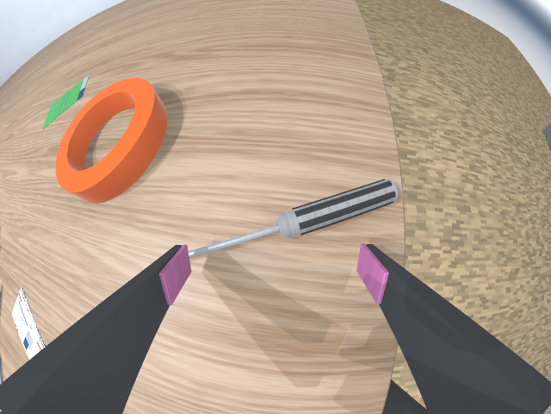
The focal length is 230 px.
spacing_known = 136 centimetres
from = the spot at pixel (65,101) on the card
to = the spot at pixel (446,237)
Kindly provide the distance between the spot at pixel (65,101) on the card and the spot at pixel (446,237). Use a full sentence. The spot at pixel (65,101) on the card and the spot at pixel (446,237) are 136 centimetres apart.
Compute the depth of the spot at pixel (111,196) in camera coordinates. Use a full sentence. The distance between the lens and the spot at pixel (111,196) is 13.7 centimetres.
